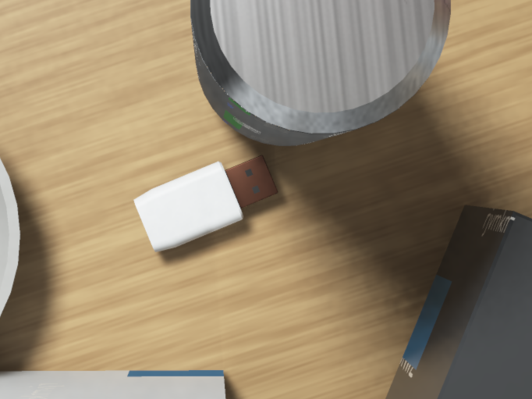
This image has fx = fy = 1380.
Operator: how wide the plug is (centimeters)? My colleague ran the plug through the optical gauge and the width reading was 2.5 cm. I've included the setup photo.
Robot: 2.5
